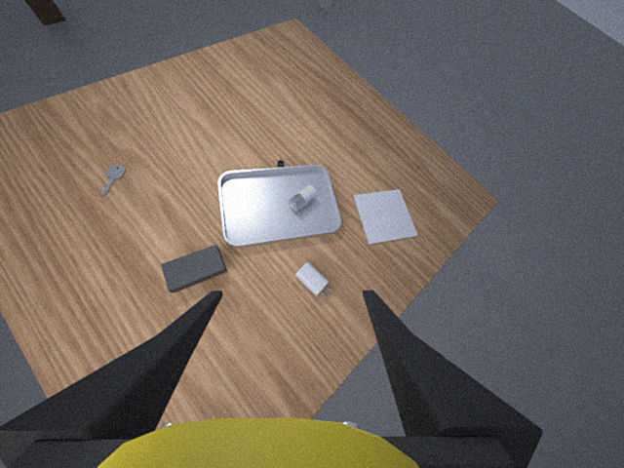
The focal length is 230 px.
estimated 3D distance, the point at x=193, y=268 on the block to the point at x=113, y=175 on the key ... 0.226 metres
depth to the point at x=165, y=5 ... 1.566 metres
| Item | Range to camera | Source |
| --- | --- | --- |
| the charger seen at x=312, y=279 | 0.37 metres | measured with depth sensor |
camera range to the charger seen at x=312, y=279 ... 0.37 metres
